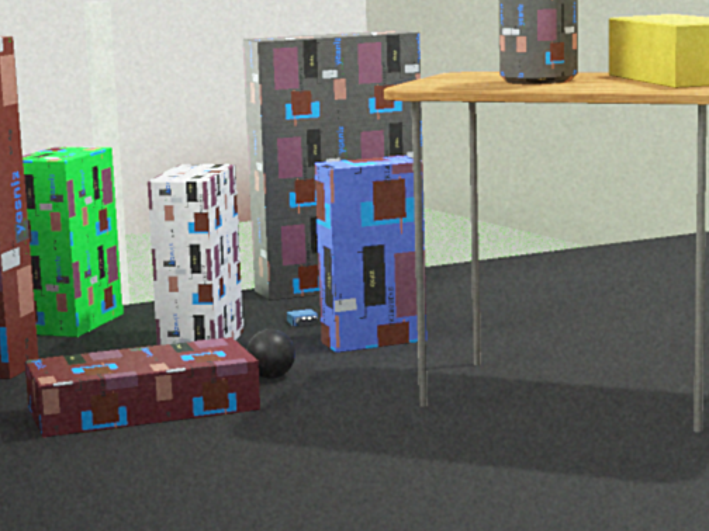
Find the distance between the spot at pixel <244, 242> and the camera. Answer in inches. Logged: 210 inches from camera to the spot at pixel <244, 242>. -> 210 inches
